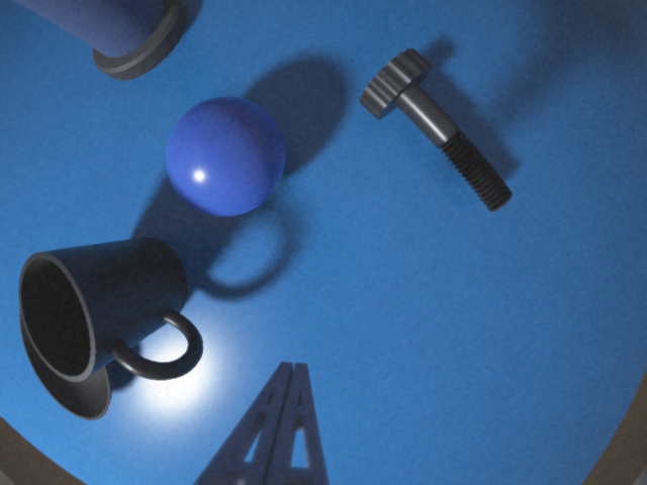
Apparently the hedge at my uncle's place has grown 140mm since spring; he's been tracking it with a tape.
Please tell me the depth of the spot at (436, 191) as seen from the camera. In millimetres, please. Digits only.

184

